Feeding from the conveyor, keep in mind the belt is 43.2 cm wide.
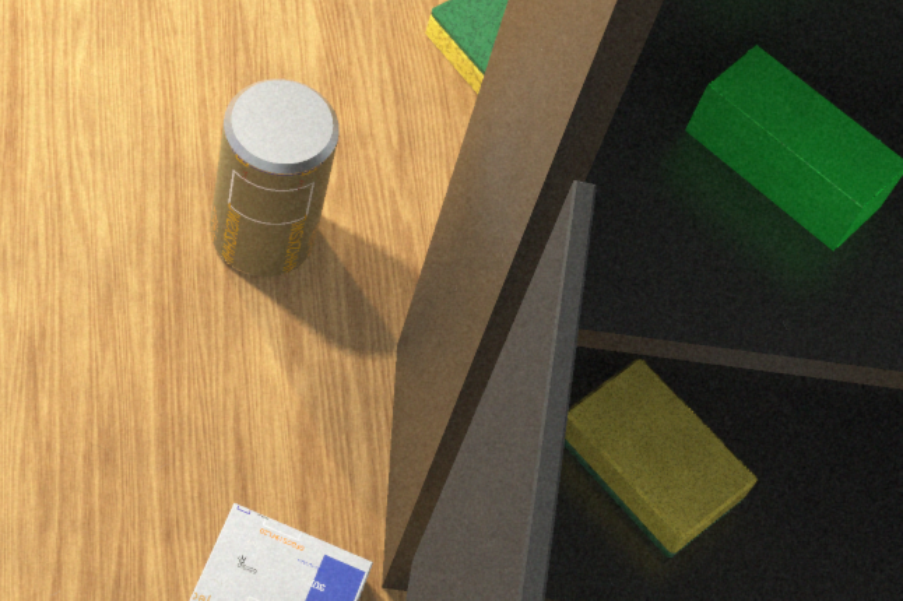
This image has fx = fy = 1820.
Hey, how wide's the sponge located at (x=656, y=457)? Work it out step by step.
Depth: about 102.9 cm
Endpoints: (610, 496), (697, 416)
Apparent size = sqrt((697 - 610)^2 + (496 - 416)^2) = 118 px
Real size = depth * apparent size / focal length = 102.9 * 118 / 1820 = 6.7 cm
